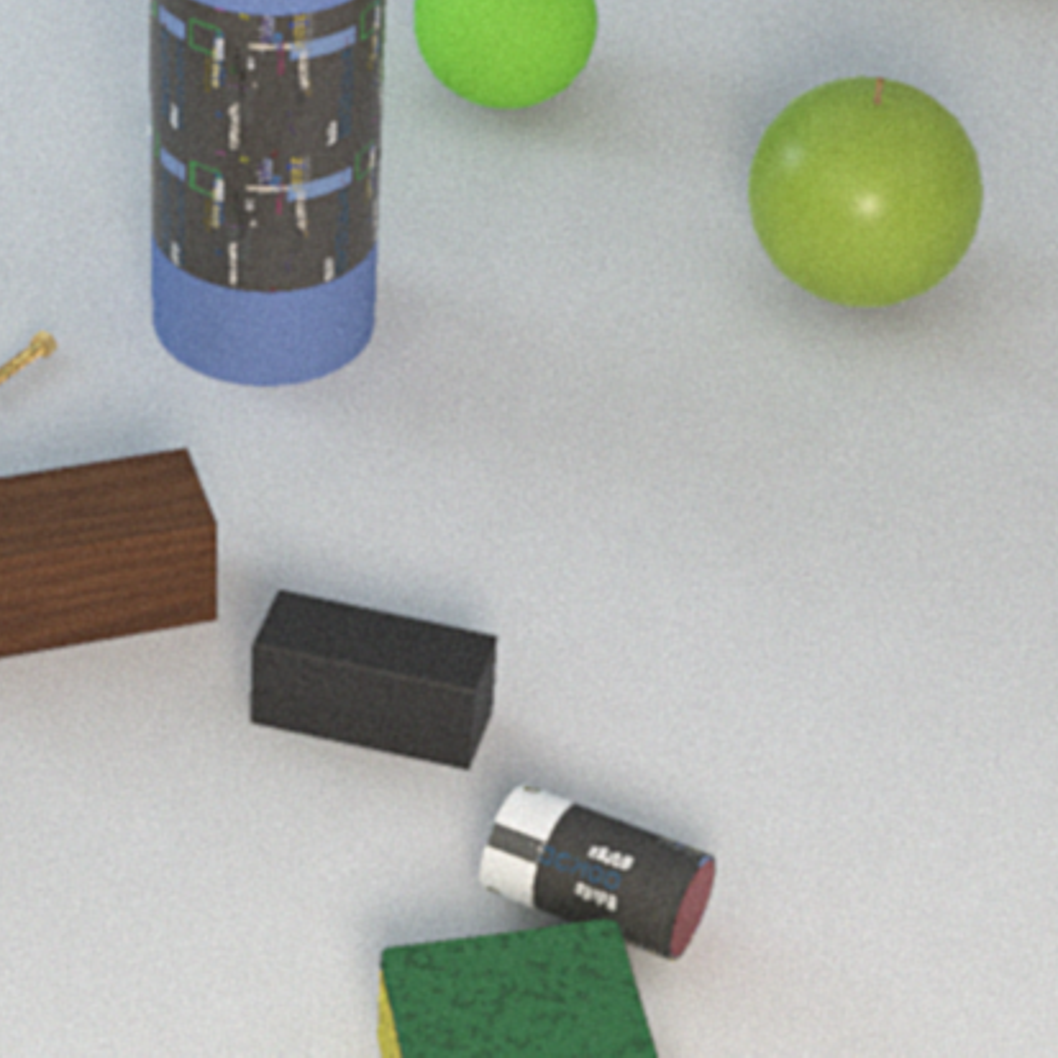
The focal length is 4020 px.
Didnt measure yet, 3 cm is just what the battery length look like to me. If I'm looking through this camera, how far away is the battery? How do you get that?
Actual span ≈ 6.5 cm
Opposite edges: (493, 831), (703, 912)
Span in the image = √((703 - 493)² + (912 - 831)²) = 225 px
Distance from the camera = focal length · actual span / span in the image = 4020 · 6.5 / 225 = 116.1 cm
